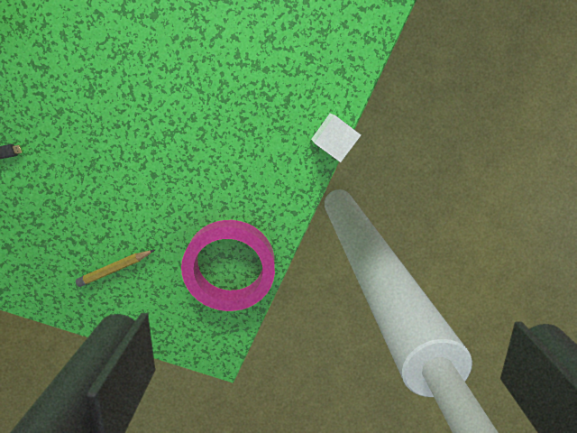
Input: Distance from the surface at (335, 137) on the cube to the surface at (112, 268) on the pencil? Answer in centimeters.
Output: about 28.5 centimeters
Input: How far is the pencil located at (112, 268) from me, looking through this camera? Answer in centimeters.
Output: about 41.9 centimeters
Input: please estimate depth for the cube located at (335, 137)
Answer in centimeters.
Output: about 36.1 centimeters
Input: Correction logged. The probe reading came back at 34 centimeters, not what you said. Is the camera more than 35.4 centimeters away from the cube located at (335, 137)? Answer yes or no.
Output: no
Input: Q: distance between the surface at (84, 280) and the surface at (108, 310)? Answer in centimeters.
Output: about 4.8 centimeters
